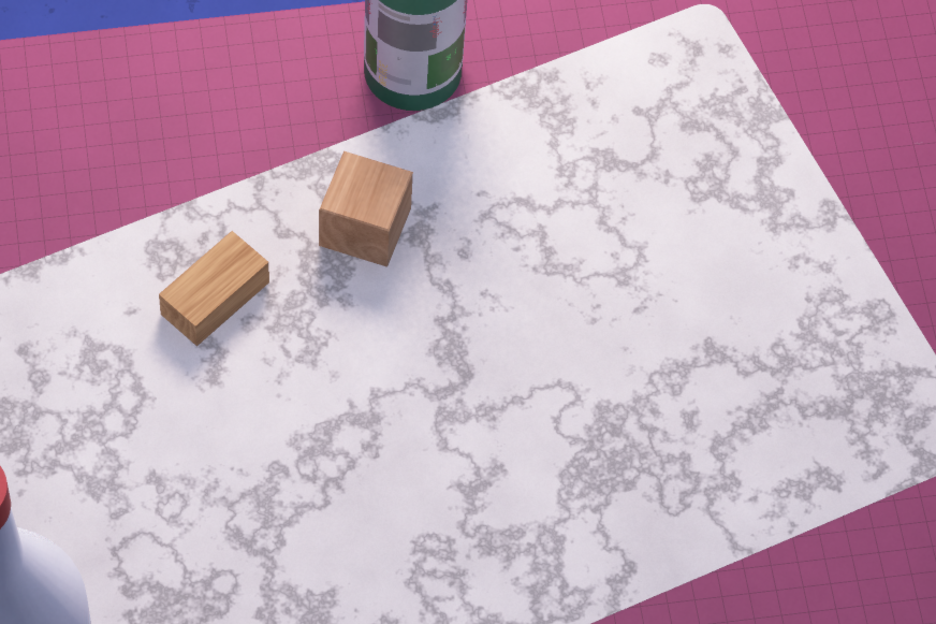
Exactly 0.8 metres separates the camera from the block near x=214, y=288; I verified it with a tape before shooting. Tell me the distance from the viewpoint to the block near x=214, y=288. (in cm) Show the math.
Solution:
Depth = 80.0 cm (as stated)
So the depth is 80.0 cm.
